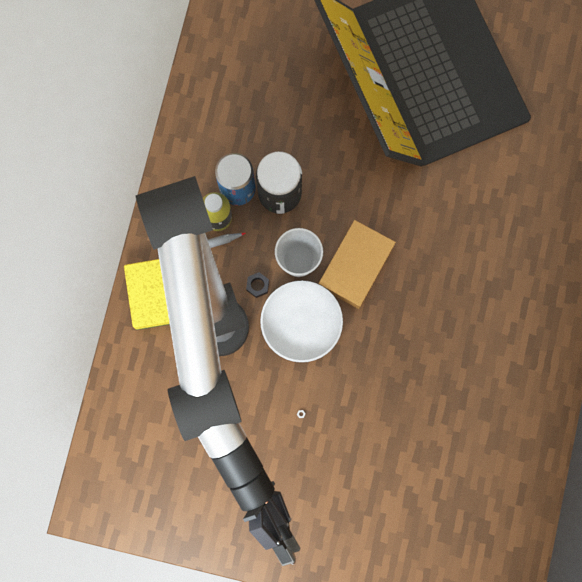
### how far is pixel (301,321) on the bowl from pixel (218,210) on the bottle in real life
25 centimeters.

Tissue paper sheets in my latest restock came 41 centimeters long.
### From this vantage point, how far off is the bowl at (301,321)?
204 centimeters.

